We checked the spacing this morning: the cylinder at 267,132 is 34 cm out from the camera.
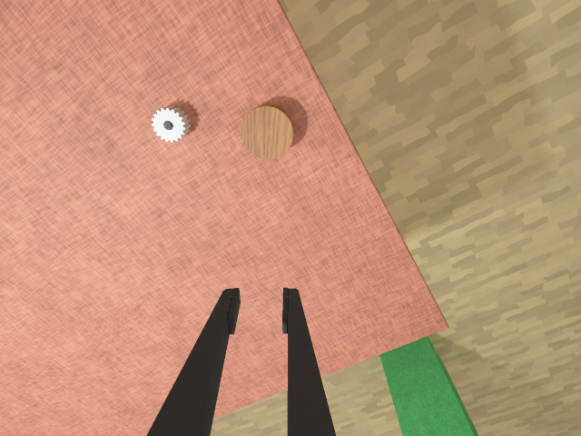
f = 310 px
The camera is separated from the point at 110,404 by 58.9 cm.
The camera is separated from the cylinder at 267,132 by 34 cm.
